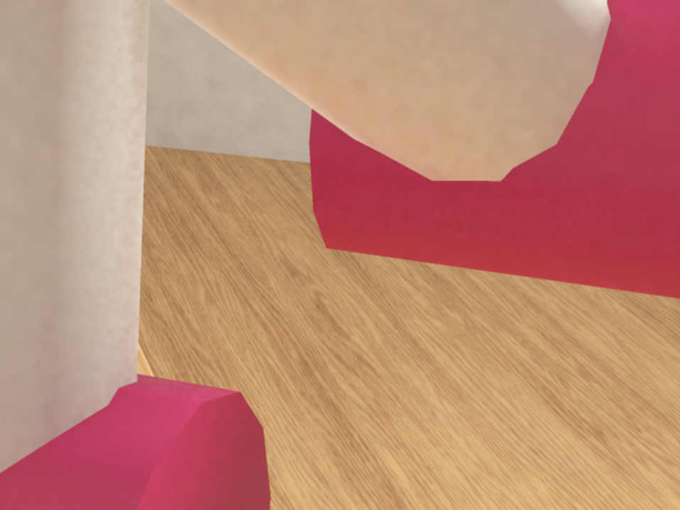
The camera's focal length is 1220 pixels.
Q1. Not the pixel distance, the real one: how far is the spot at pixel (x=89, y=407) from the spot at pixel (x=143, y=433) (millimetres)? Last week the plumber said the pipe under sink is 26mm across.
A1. 12

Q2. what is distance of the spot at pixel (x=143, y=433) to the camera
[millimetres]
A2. 209

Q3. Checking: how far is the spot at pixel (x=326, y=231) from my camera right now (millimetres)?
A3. 341

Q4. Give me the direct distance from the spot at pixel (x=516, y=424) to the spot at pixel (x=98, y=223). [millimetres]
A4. 1638

